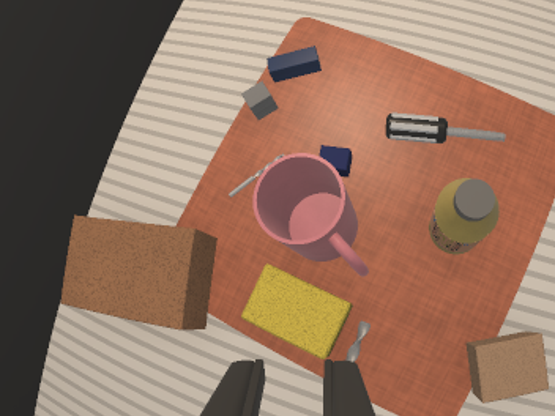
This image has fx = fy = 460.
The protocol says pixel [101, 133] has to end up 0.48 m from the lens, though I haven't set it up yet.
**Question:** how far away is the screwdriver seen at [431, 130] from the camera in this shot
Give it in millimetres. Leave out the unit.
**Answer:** 422

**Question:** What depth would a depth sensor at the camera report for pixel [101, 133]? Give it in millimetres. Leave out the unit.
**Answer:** 812

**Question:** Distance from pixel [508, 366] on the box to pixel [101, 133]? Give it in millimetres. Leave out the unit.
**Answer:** 758

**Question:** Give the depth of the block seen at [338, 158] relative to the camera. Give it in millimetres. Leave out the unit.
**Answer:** 441

